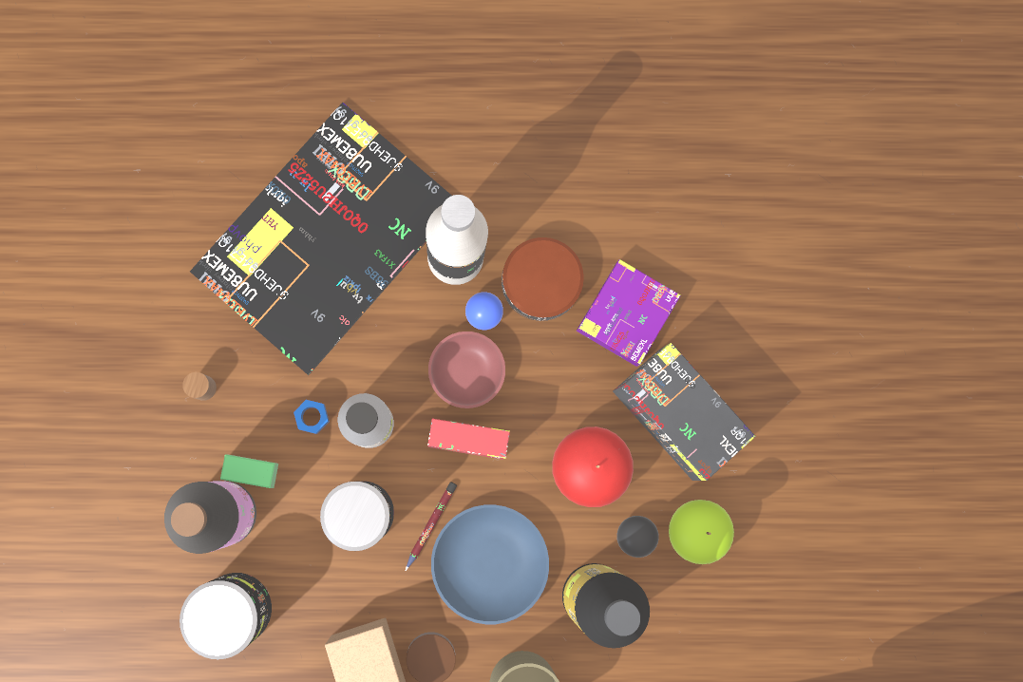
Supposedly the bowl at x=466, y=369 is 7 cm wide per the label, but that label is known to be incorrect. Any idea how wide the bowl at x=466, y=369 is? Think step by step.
Distance ~ 130.6 cm
Edges: (428, 369), (504, 369)
Size in the image = 504 - 428 = 76 px
Focal length ~ 1240 px
Real size = distance * size in the image / focal length = 130.6 * 76 / 1240 = 8.0 cm
